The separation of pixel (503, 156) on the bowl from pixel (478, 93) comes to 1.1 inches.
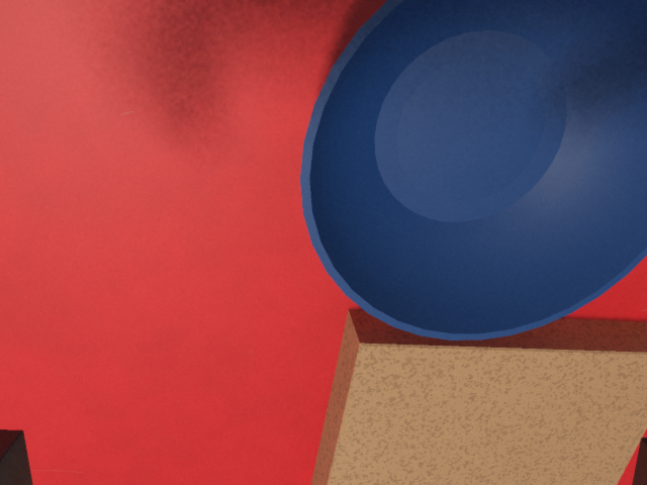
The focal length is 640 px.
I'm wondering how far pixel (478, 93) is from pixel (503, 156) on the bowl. 1.1 inches
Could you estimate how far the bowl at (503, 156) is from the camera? Roughly 9.5 inches
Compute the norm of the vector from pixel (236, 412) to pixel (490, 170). Roughly 6.1 inches
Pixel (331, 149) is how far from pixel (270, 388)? Roughly 4.9 inches
